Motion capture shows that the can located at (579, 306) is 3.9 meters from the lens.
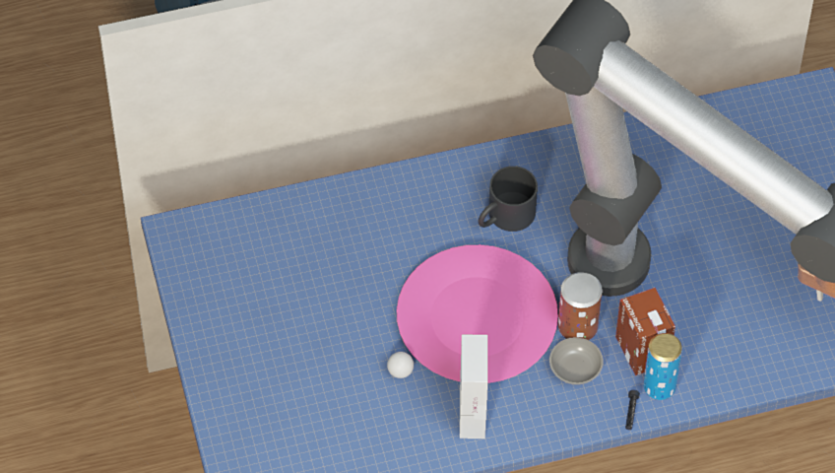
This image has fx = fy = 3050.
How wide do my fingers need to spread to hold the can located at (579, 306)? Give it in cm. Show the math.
Depth ≈ 390.0 cm (your figure)
Edges: (560, 304), (600, 308)
Size in pixels = sqrt((600 - 560)^2 + (308 - 304)^2) = 40 px
Actual size = depth * size in pixels / focal length = 390.0 * 40 / 3050 = 5.1 cm
